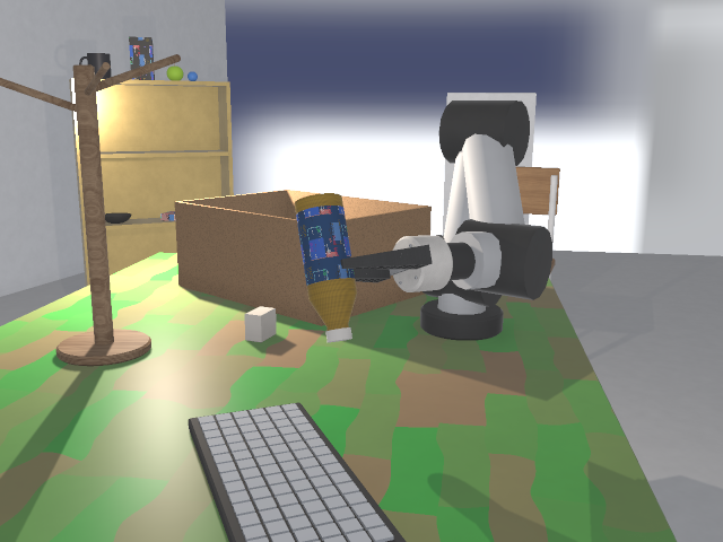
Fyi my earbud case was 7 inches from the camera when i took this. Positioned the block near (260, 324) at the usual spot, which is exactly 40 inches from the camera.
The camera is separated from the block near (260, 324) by 40 inches.
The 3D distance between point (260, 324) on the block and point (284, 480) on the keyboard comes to 17 inches.
